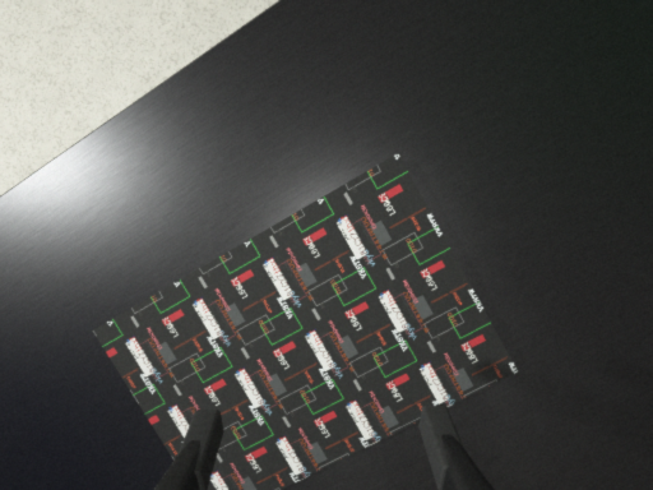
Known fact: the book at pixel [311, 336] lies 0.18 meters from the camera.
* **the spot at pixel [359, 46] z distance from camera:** 0.174 meters
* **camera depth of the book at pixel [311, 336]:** 0.18 meters
